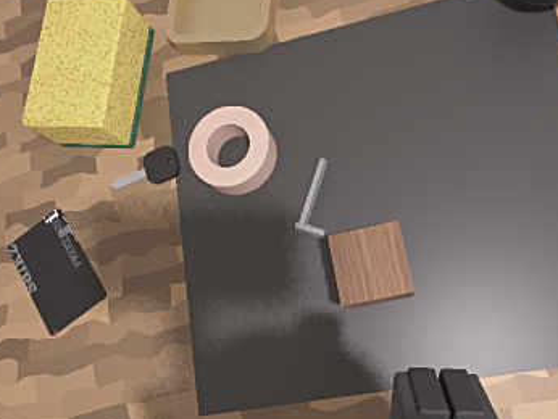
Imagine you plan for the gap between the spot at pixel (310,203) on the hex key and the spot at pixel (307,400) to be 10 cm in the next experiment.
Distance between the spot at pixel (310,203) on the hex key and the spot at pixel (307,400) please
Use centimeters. 13.1 cm
